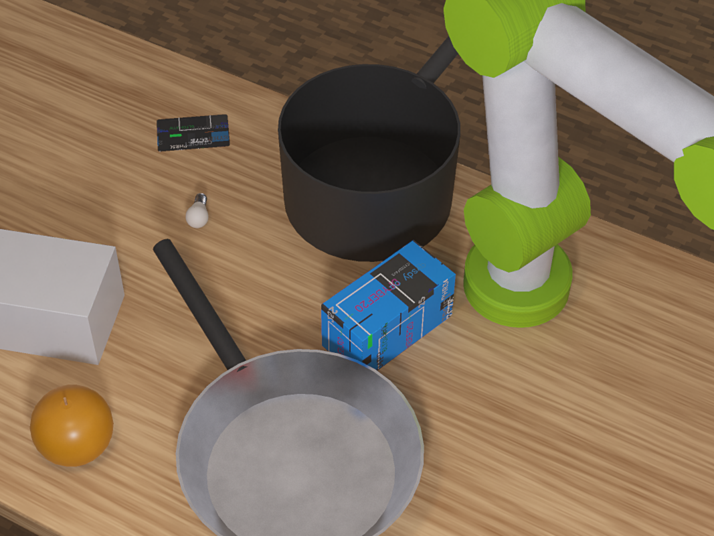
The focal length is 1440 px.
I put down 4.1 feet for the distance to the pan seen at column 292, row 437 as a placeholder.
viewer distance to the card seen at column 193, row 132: 5.7 feet
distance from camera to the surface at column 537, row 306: 5 feet
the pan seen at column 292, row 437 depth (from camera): 4.8 feet
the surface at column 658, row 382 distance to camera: 4.9 feet
